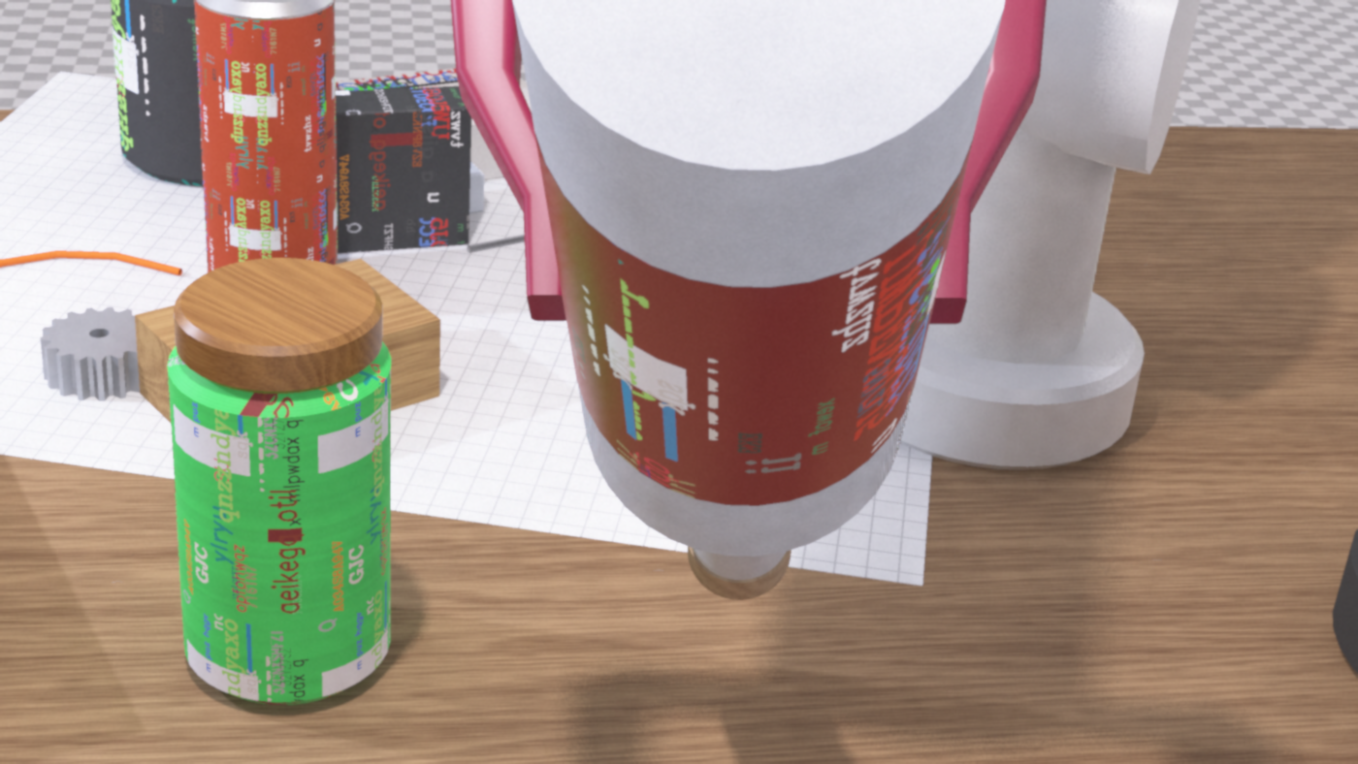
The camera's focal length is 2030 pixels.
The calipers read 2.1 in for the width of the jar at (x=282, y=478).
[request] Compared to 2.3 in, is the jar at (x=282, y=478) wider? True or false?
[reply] false
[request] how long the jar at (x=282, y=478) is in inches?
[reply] 4.6 in end to end.
